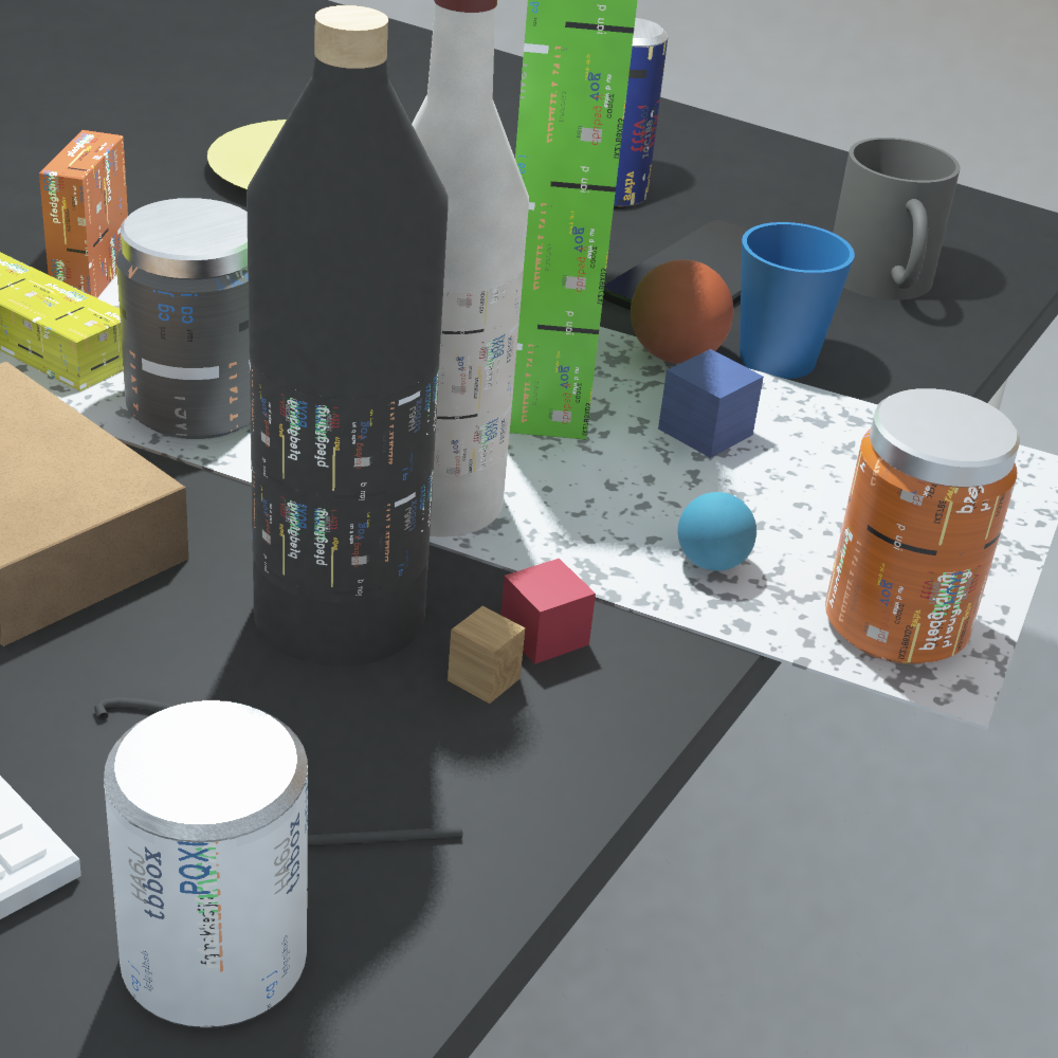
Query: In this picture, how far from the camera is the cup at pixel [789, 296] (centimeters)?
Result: Approx. 108 cm
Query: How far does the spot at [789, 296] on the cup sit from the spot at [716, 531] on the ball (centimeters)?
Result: Approx. 23 cm
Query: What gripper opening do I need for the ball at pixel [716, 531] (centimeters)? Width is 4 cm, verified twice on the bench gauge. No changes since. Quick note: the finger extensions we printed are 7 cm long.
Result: 4 cm
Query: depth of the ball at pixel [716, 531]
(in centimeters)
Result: Approx. 88 cm
